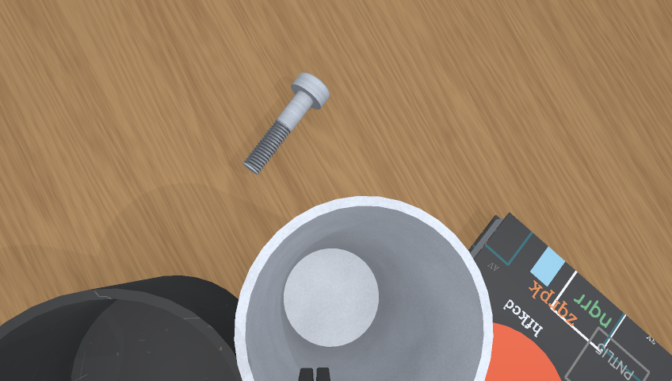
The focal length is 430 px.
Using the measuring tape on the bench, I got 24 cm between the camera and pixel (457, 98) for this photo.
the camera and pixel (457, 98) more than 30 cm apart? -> nope
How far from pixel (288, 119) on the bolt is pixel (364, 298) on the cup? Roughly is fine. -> approx. 10 cm
